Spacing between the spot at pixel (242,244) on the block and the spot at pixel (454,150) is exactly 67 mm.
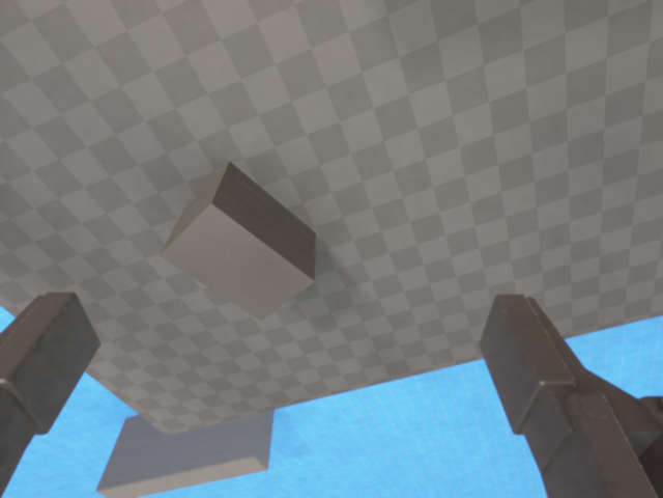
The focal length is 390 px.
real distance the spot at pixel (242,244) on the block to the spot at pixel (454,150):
67 mm
